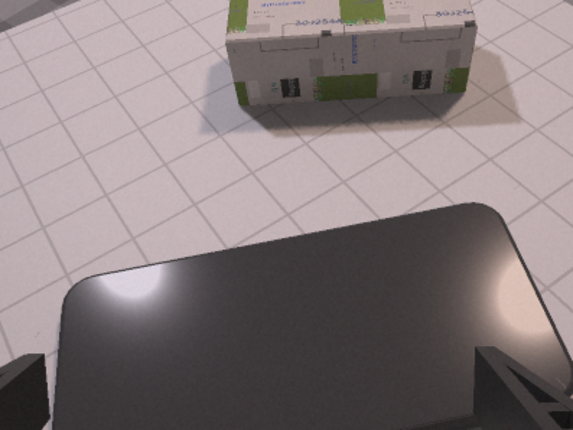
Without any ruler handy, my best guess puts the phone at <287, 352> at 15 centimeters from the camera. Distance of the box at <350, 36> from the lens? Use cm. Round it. 21 centimeters
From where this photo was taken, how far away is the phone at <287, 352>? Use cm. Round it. 17 centimeters
